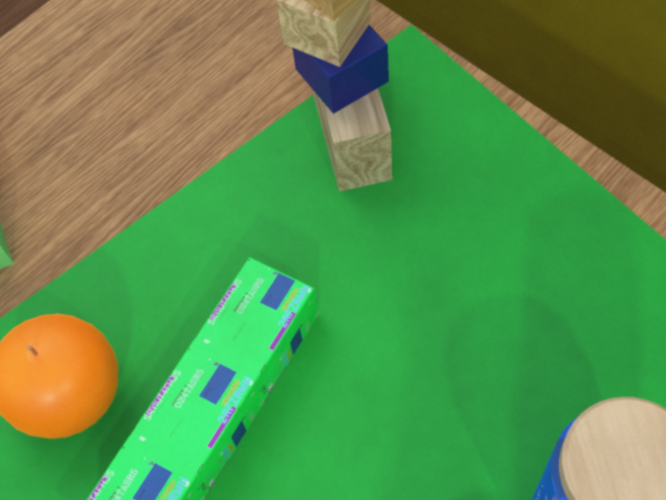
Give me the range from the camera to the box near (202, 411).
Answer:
approximately 56.7 cm
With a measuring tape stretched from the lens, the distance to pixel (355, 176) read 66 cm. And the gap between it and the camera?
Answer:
66 cm
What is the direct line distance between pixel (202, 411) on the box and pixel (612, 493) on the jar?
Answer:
approximately 24 cm
